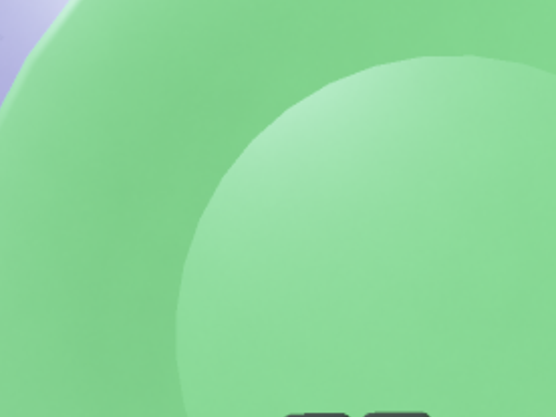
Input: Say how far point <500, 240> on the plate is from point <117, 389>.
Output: about 10.7 cm
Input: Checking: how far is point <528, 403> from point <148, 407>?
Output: about 9.9 cm
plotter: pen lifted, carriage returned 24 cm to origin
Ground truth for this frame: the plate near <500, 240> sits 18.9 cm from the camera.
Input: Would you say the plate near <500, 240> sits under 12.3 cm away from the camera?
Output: no
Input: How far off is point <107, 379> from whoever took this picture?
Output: about 21.8 cm
